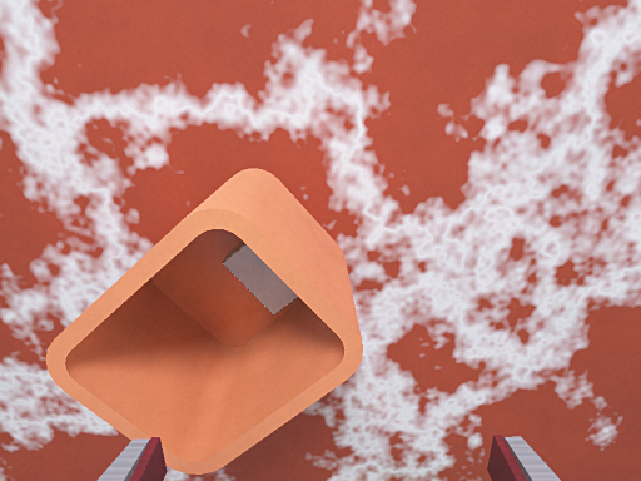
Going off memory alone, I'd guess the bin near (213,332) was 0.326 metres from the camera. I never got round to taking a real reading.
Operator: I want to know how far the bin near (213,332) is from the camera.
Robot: It's roughly 0.244 metres from the lens.
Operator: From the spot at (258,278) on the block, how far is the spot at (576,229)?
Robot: Close to 0.192 metres.
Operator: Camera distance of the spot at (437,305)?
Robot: The depth is 0.244 metres.
